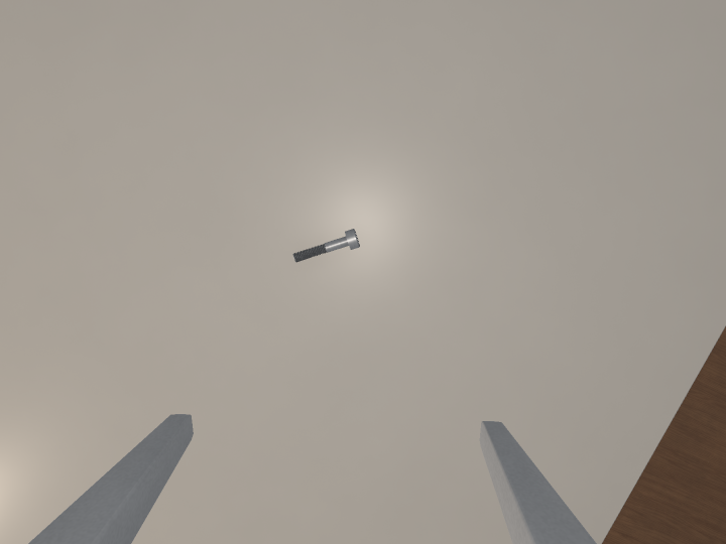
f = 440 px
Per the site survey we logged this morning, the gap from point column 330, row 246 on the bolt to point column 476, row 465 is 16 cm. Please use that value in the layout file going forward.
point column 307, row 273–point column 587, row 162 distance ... 16.9 cm
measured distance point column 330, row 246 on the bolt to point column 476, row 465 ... 16 cm
